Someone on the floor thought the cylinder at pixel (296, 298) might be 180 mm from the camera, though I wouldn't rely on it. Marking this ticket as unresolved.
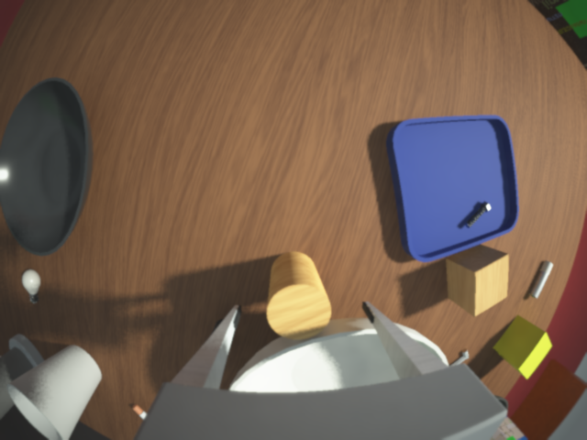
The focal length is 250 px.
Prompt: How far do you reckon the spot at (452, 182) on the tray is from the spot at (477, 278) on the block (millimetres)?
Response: 85 mm

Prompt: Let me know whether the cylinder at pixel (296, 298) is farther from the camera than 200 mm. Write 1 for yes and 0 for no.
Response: 0

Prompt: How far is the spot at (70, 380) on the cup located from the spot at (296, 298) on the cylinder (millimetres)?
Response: 268 mm

